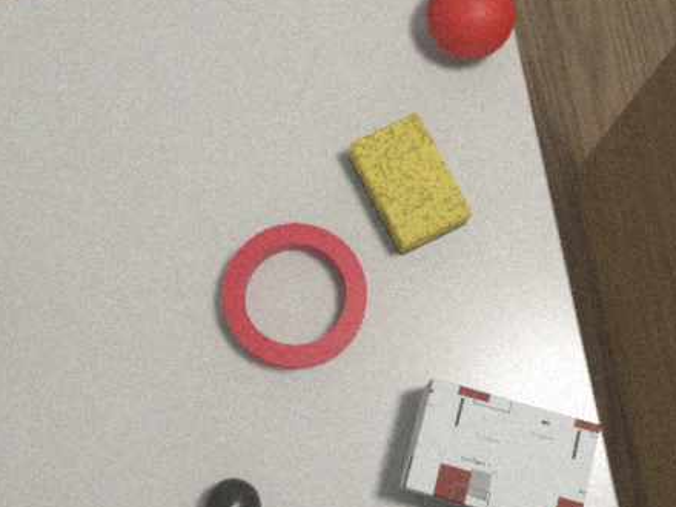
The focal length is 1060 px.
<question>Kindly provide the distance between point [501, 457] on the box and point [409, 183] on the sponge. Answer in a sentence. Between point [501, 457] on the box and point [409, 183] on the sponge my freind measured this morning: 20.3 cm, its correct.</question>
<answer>No need to estimate: it's 20.3 cm.</answer>
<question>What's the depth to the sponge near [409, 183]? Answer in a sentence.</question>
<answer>The camera is 76.4 cm from the sponge near [409, 183].</answer>
